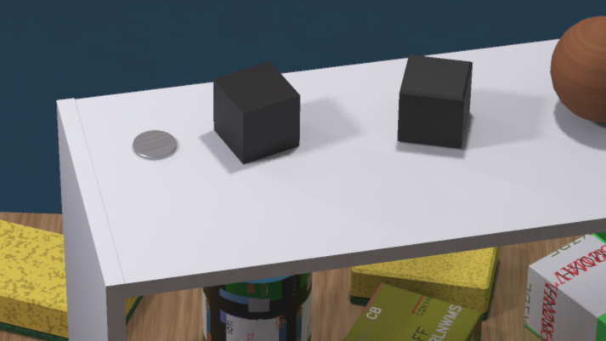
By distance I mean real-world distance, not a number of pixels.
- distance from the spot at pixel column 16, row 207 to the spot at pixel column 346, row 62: 0.42 m.
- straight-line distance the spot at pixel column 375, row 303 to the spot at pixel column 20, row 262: 0.23 m.
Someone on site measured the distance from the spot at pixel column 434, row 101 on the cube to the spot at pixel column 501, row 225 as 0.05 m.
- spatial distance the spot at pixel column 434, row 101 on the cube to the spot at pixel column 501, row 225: 0.05 m.
